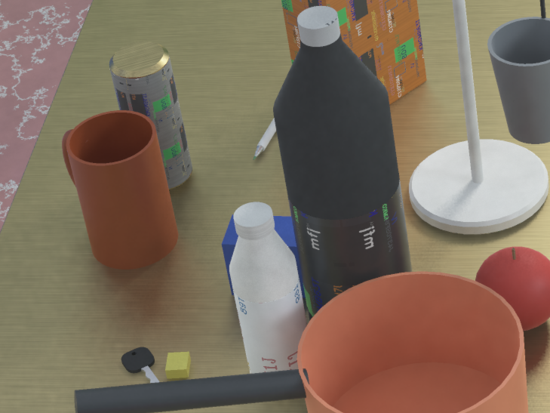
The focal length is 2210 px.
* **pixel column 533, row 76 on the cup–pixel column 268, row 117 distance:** 42 cm
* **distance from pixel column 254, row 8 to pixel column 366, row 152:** 59 cm
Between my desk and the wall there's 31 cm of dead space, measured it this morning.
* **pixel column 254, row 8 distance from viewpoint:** 221 cm
